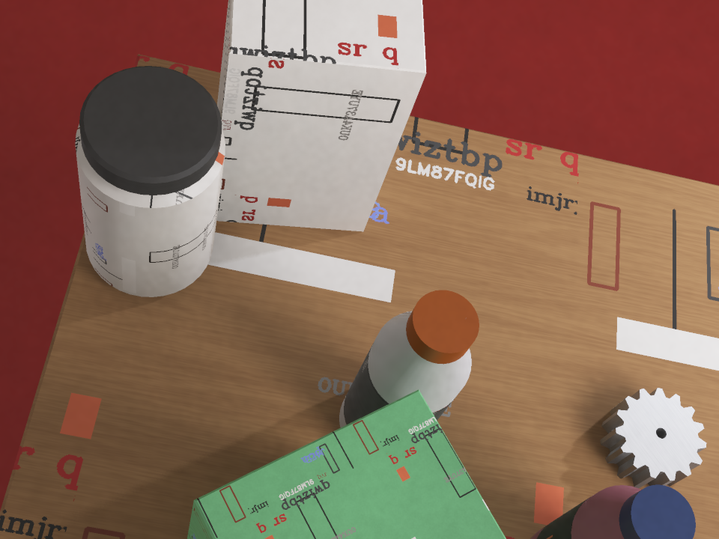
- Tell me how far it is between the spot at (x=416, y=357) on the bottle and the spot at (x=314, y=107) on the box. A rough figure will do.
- Roughly 5 in.
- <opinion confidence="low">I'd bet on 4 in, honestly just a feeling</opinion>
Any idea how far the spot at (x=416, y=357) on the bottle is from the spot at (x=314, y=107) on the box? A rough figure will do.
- Estimated: 5 in.
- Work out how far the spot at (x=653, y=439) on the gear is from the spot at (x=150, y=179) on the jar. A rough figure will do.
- It's about 12 in.
